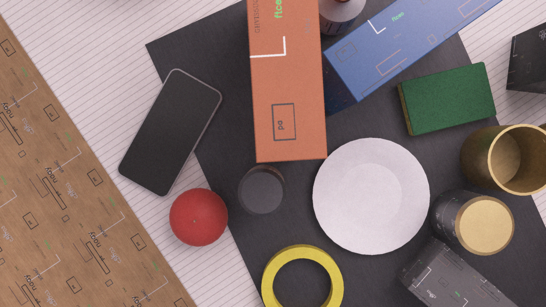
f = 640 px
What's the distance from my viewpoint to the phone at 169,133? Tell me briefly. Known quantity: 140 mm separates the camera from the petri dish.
820 mm, roughly.
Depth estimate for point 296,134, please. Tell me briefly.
499 mm from the camera.
